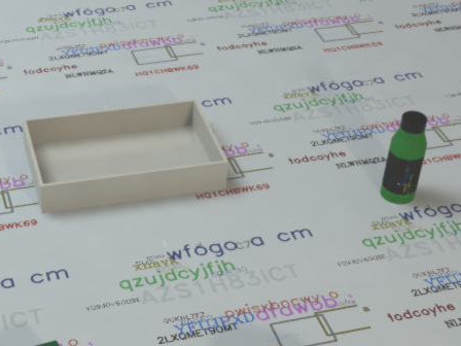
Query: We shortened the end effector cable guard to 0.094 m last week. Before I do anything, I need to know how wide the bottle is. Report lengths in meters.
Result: 0.04 m
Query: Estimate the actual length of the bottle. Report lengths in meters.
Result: 0.12 m
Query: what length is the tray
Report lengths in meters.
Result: 0.24 m
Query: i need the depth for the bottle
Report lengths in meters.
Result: 1.2 m
